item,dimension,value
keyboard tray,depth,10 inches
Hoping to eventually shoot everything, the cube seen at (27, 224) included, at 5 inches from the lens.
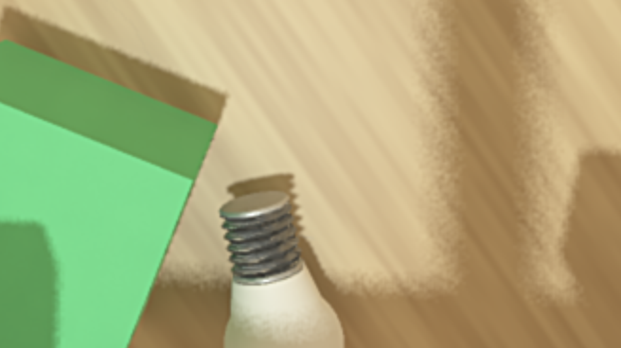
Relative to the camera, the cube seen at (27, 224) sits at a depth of 6 inches.
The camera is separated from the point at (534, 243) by 8 inches.
